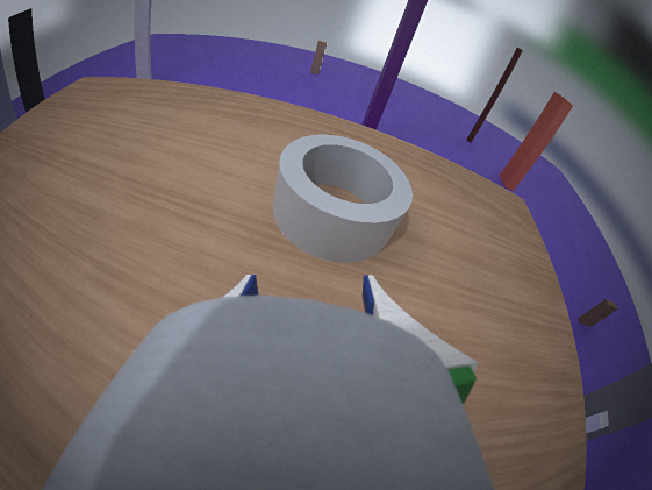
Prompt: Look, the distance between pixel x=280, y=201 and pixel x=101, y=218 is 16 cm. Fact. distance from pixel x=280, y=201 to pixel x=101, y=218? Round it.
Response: 16 cm.

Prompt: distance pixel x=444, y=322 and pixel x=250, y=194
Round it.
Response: Around 20 cm.

